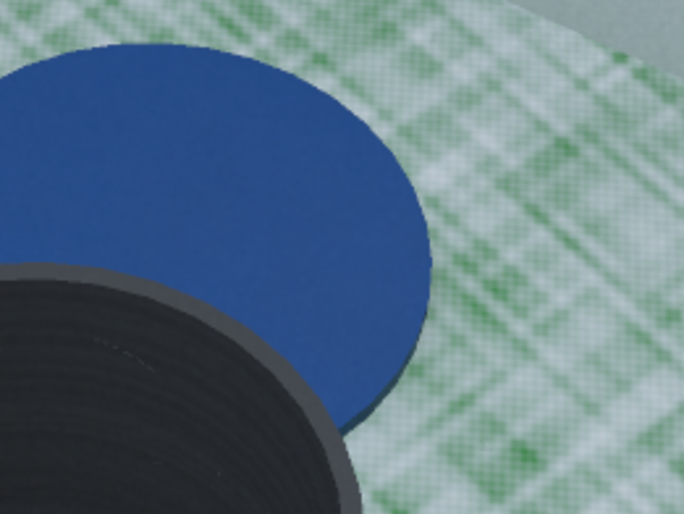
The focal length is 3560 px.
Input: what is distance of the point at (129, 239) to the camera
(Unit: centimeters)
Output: 62.1 cm
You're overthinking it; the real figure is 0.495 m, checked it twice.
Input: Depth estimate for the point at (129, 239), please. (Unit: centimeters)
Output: 49.5 cm
